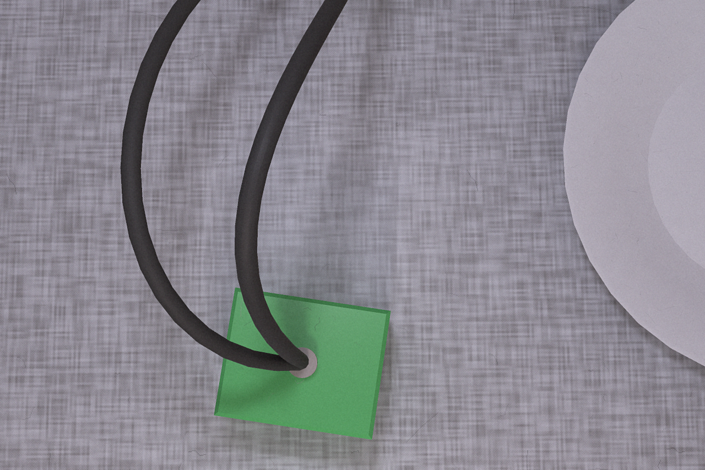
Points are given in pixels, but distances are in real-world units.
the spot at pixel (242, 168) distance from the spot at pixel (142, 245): 195 millimeters
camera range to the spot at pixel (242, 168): 581 millimeters
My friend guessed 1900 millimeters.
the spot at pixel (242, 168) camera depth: 581 millimeters
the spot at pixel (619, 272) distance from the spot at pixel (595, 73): 108 millimeters
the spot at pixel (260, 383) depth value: 509 millimeters
